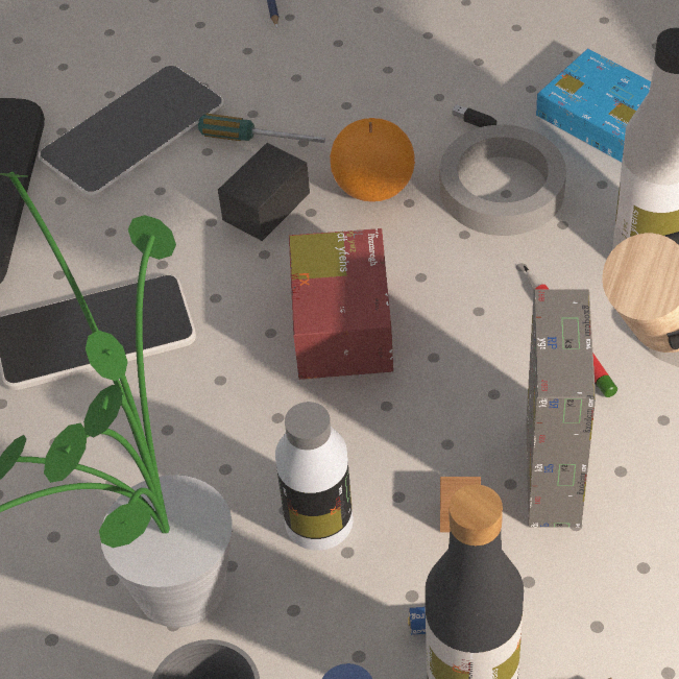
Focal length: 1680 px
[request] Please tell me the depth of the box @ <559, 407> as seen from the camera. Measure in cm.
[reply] 108.9 cm
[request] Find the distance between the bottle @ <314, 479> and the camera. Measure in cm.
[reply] 112 cm
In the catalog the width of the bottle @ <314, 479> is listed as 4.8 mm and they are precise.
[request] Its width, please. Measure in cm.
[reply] It looks closer to 4.8 cm, so I'd double-check that 4.8 mm.
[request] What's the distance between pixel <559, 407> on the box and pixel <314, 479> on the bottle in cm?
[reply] 17.3 cm
